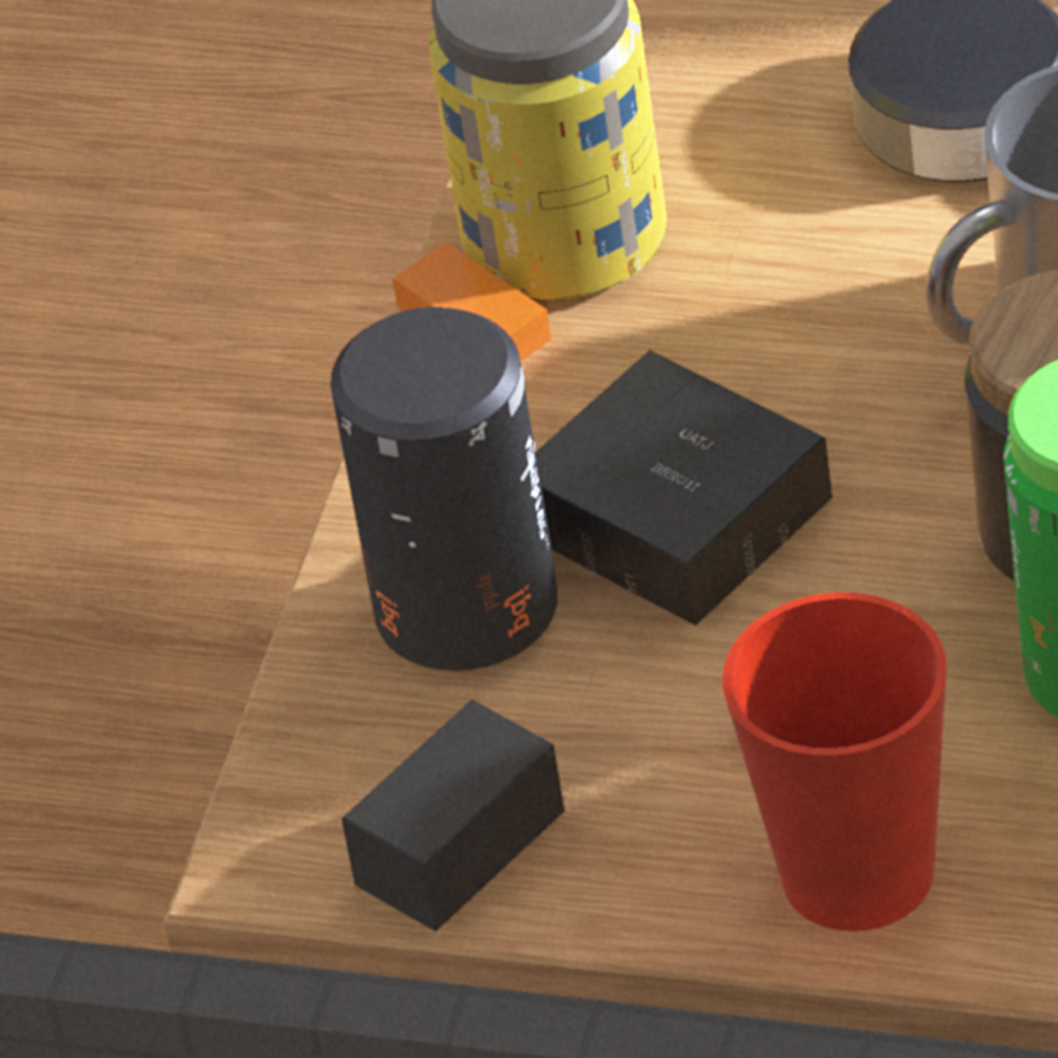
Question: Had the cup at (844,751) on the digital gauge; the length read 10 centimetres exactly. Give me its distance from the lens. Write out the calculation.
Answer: Physical span = 10.0 cm (given)
Opposite edges: (834, 593), (834, 928)
Span in the image = 928 - 593 = 335 px
Focal length ≈ 6380 px
Distance from the camera = focal length · physical span / span in the image = 6380 · 10.0 / 335 = 190.4 cm
